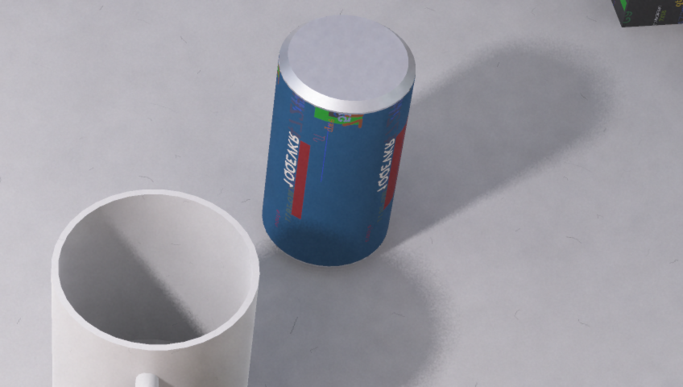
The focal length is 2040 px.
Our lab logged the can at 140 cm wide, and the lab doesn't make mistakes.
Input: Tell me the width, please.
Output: 140 cm can't be right. It looks like about 6.5 cm.
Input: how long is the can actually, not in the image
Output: approximately 13.2 cm
